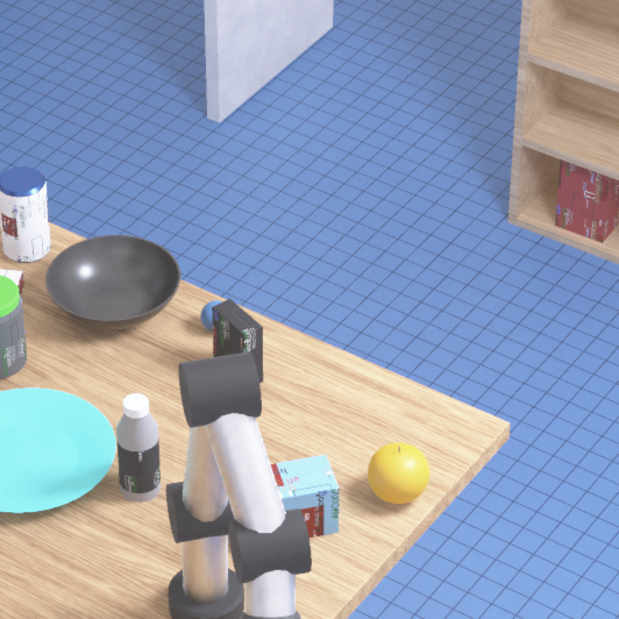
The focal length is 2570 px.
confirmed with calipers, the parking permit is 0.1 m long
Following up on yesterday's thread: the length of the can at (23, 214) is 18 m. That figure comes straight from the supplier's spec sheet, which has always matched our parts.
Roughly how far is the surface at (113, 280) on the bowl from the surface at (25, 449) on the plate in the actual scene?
0.35 m.
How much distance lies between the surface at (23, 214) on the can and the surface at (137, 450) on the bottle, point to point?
0.5 m.
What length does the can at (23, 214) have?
About 0.13 m, going by the photo. Is 18 m a typo?
